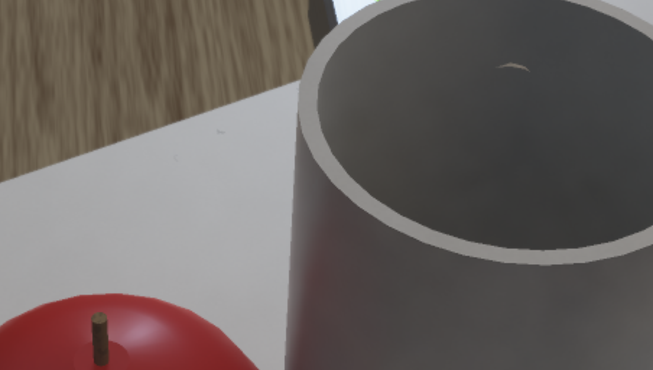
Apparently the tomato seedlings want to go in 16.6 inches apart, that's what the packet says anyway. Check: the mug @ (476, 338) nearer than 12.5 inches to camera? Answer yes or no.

yes

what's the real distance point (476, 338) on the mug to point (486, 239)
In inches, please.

3.1

